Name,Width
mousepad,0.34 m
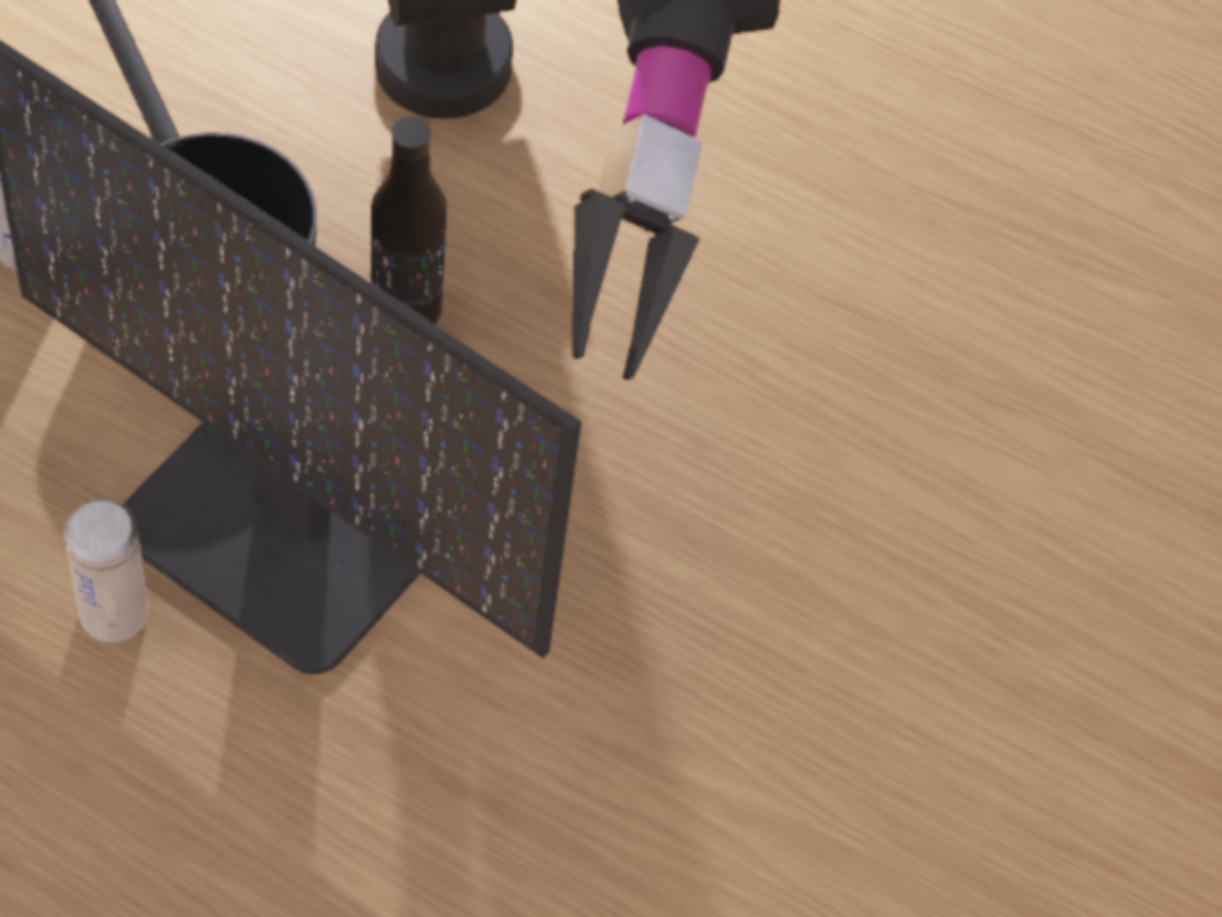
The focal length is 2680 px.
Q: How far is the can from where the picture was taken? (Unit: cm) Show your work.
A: Real size ≈ 5.1 cm
Edges: (73, 576), (143, 565)
Size in pixels = √((143 − 73)² + (576 − 565)²) = 71 px
Depth = focal length × real size / size in pixels = 2680 × 5.1 / 71 = 192.5 cm
